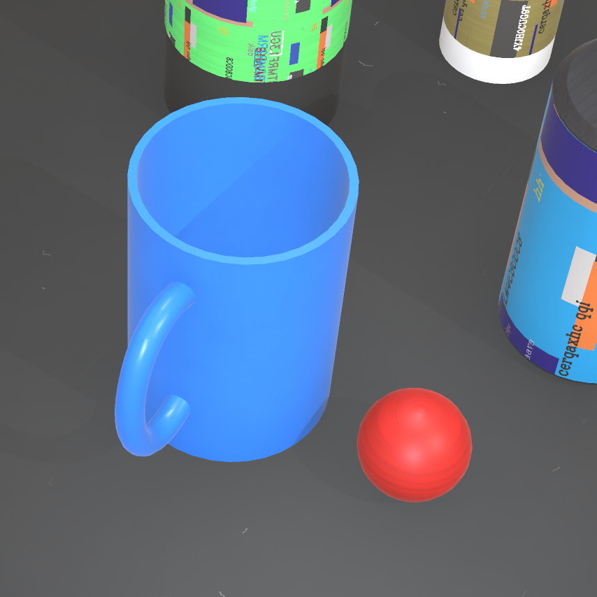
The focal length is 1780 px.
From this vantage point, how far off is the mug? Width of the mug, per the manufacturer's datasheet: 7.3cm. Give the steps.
Physical size = 7.3 cm (from the question)
Edges: (128, 273), (344, 285)
Apparent size = sqrt((344 - 128)^2 + (285 - 273)^2) = 216 px
Distance = focal length * physical size / apparent size = 1780 * 7.3 / 216 = 60.2 cm
